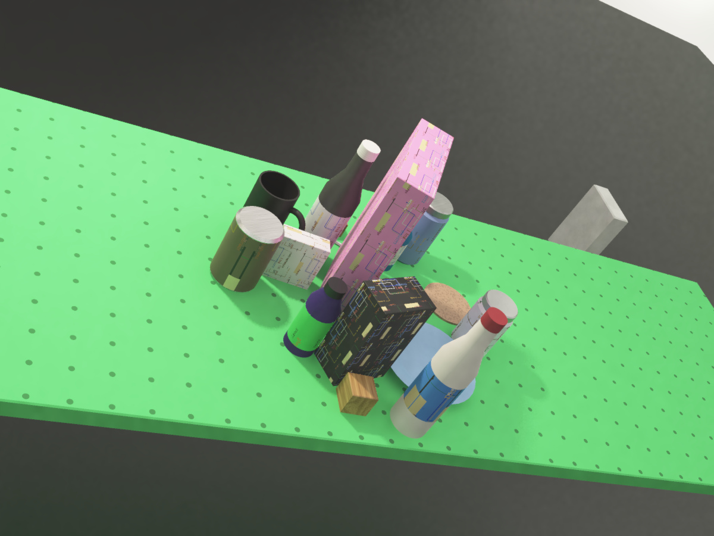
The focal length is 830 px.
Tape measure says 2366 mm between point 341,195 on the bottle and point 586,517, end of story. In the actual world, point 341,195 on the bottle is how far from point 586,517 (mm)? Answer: 2366
